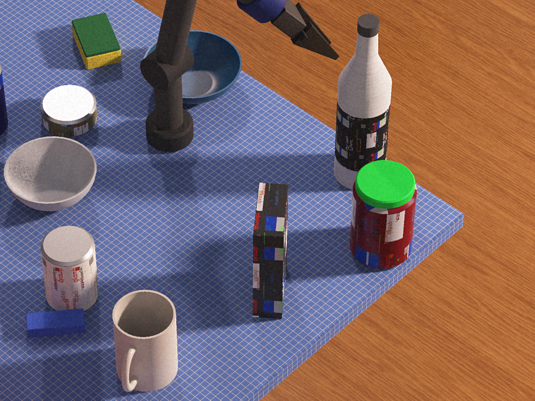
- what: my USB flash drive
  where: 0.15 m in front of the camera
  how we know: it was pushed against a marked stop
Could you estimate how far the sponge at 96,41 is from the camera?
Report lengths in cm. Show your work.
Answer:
Actual size ≈ 6.2 cm
Endpoints: (78, 48), (114, 33)
Size in pixels = √((114 - 78)² + (48 - 33)²) = 39 px
Focal length ≈ 2030 px
Depth = focal length · actual size / size in pixels = 2030 · 6.2 / 39 = 322.7 cm
